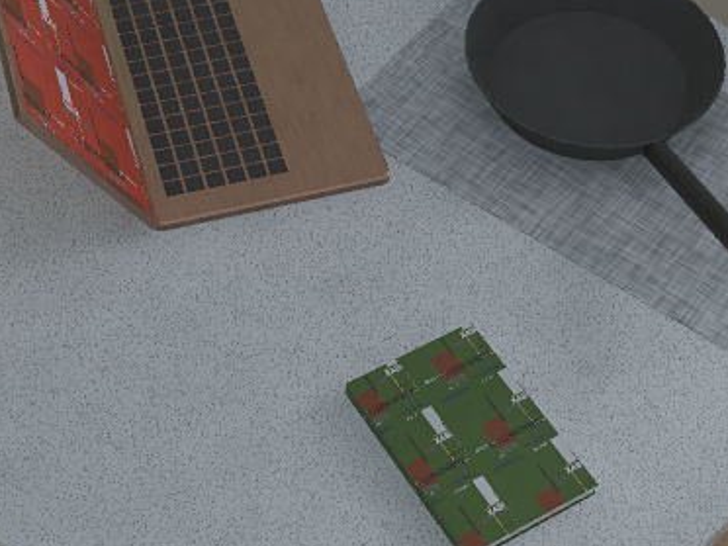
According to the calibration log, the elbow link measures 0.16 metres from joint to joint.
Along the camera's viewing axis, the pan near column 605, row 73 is 1.56 metres out.
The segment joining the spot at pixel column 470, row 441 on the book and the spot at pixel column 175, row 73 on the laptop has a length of 0.47 metres.
